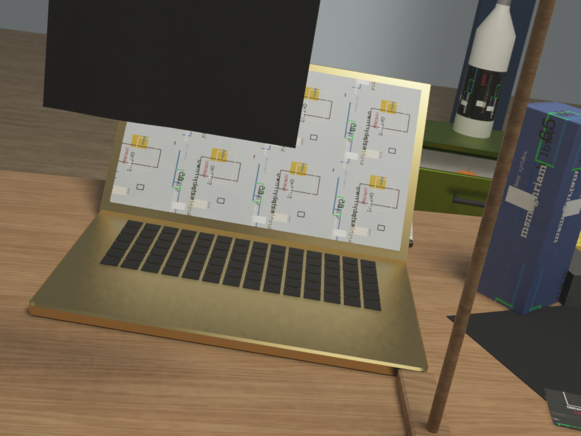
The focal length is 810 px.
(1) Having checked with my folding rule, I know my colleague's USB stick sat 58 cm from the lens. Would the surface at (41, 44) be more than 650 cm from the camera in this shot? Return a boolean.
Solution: false
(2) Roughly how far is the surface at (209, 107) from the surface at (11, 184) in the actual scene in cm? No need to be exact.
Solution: Close to 51 cm.
